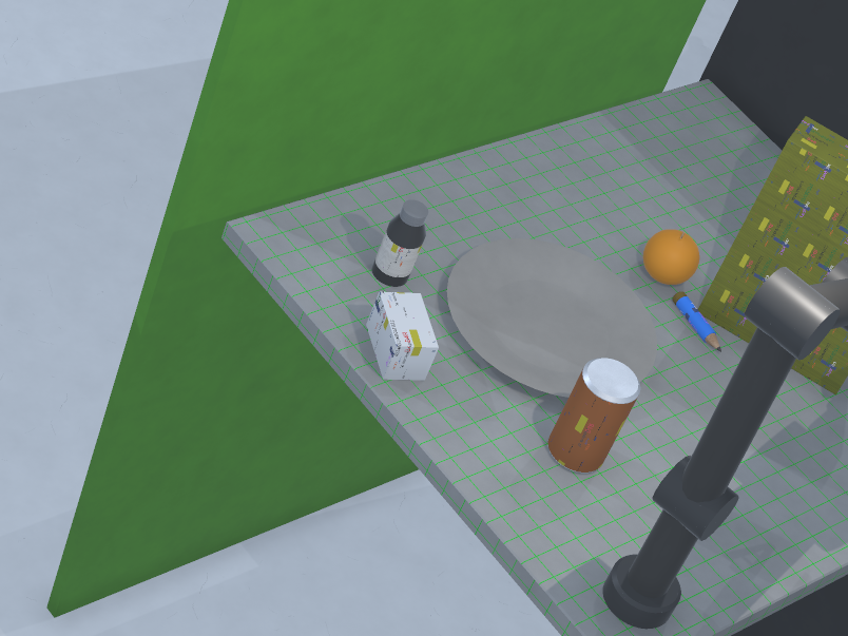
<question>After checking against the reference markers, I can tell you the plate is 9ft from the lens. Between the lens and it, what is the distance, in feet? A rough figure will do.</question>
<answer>9ft</answer>
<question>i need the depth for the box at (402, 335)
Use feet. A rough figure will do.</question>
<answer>8ft</answer>
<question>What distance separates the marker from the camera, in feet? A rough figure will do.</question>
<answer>9ft</answer>
